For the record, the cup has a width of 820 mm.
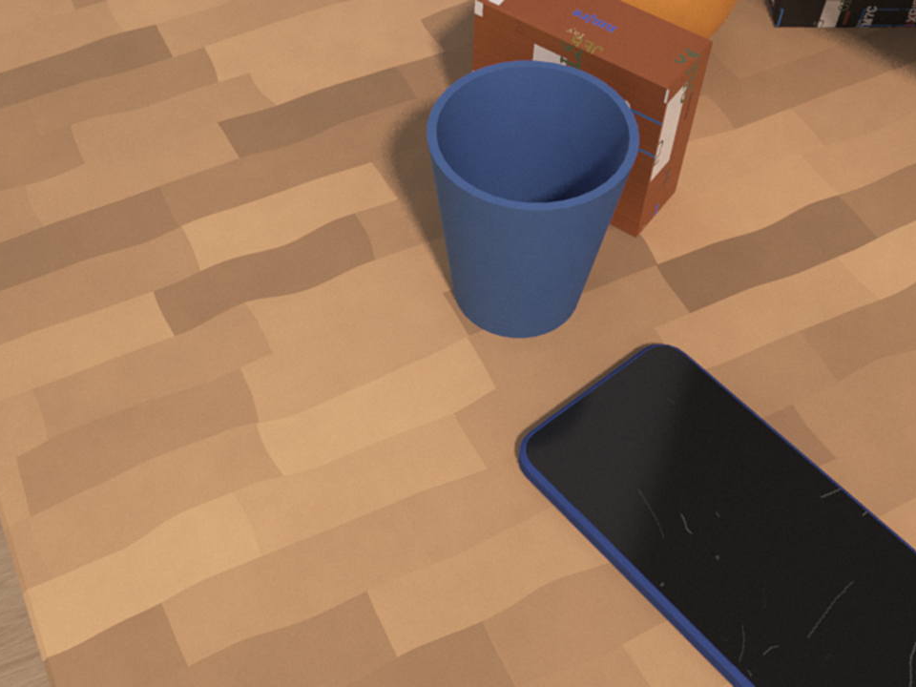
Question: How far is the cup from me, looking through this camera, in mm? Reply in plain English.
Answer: Roughly 423 mm.

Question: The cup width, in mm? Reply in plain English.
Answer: About 60 mm, going by the photo. Is 820 mm a typo?

